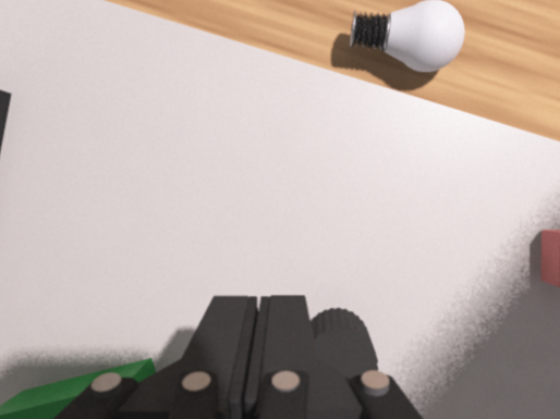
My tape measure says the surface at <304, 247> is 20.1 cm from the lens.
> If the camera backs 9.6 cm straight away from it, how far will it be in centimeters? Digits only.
29.7
